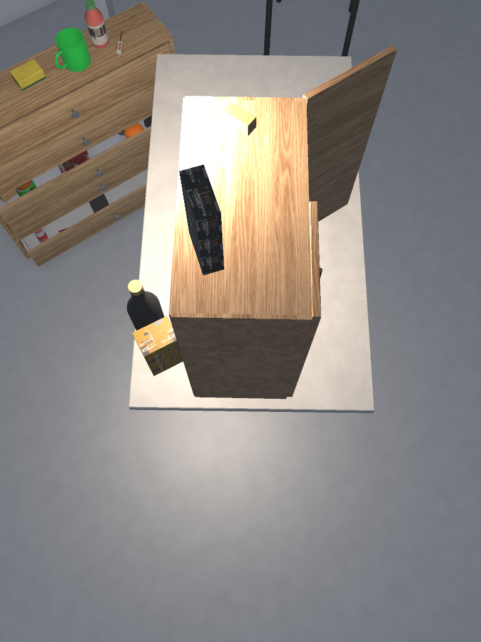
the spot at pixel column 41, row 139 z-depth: 204.5 cm.
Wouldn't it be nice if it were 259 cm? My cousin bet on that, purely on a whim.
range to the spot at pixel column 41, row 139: 204.5 cm.
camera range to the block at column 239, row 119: 104.9 cm.
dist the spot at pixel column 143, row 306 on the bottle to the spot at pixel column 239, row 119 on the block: 46.6 cm.
